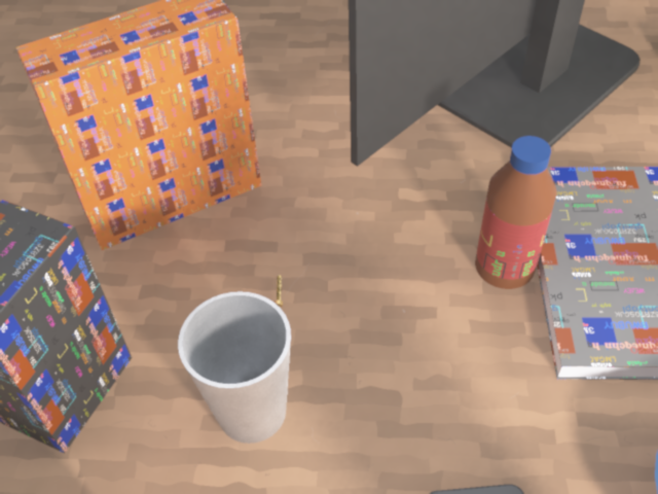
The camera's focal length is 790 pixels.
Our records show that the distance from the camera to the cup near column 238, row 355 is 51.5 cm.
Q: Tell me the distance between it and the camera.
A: The answer is 51.5 cm.
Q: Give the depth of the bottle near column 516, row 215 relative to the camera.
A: Depth: 52 cm.
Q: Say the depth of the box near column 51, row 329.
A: The camera is 45.6 cm from the box near column 51, row 329.
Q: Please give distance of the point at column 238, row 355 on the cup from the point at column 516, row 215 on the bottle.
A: 20.4 cm
